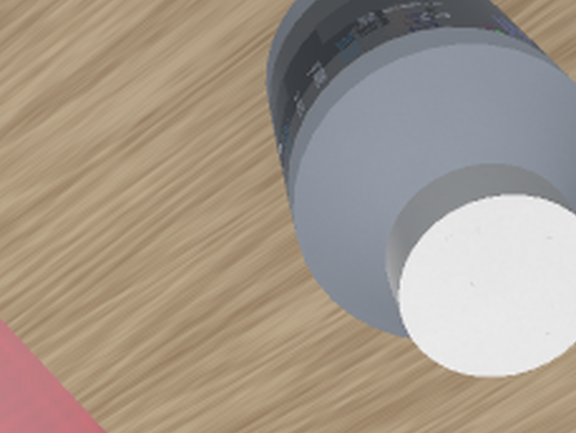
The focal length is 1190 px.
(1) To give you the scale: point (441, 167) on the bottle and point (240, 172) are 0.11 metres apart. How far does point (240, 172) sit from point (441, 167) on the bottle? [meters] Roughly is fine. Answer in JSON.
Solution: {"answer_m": 0.11}
